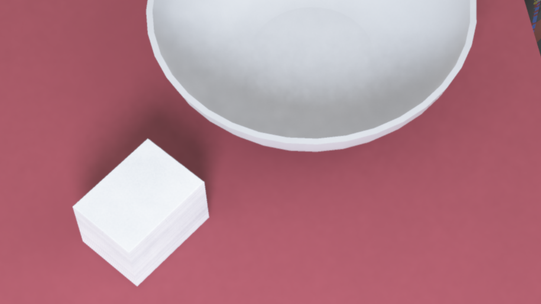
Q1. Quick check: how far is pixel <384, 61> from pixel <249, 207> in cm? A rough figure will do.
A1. Approximately 11 cm

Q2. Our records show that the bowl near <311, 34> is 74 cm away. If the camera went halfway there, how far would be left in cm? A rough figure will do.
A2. 37 cm

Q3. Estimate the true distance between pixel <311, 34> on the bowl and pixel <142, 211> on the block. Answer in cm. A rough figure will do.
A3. Approximately 15 cm

